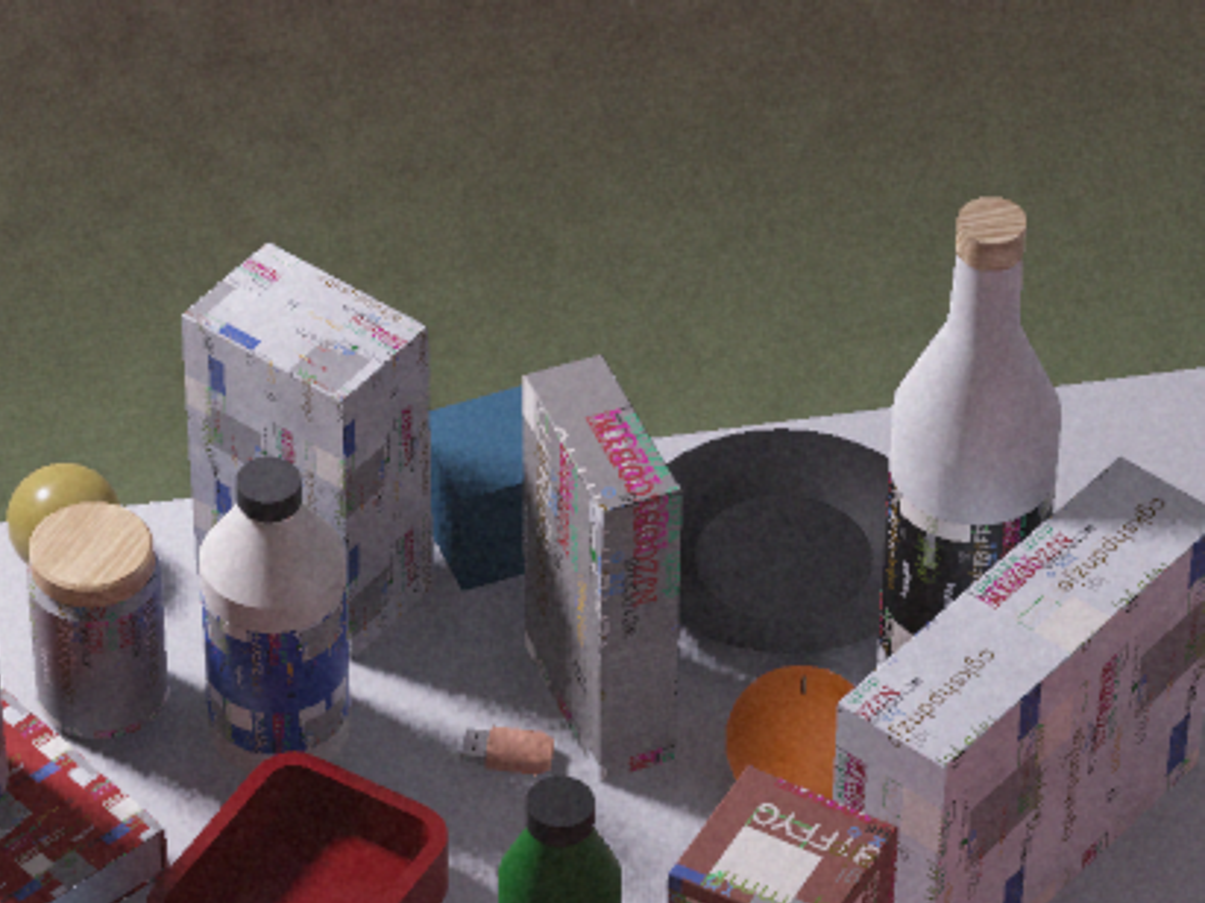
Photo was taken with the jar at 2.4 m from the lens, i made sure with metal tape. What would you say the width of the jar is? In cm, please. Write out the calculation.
Distance = 240.0 cm (your figure)
Edge pixels: (30, 626), (161, 614)
Size in pixels = sqrt((161 - 30)^2 + (626 - 614)^2) = 132 px
Focal length ≈ 5870 px
Physical size = distance * size in pixels / focal length = 240.0 * 132 / 5870 = 5.4 cm
